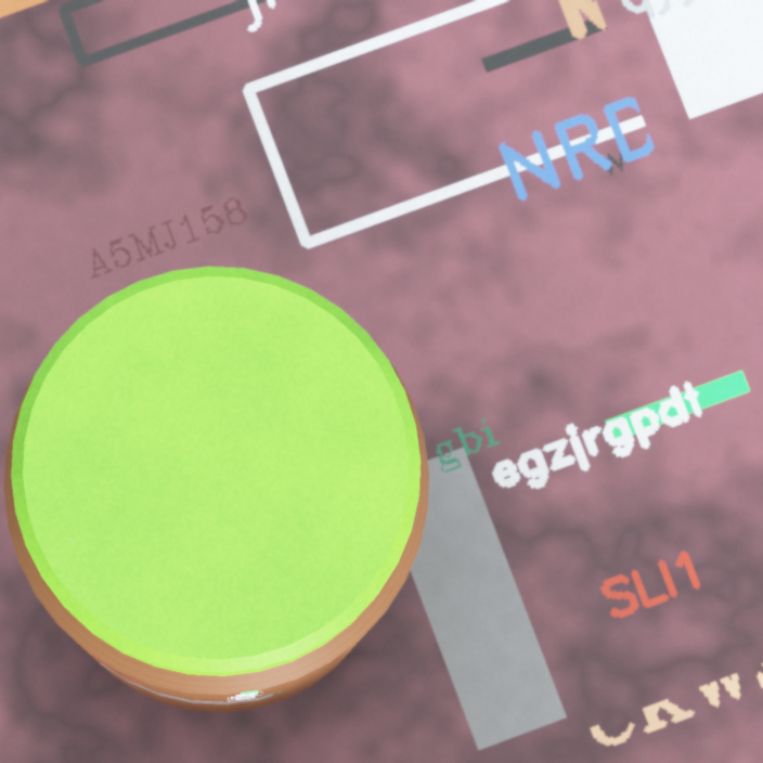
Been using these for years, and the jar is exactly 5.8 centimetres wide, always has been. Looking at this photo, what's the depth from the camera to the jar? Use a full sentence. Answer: The distance from the camera to the jar is 32.9 centimetres.
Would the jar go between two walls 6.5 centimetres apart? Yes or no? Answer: yes
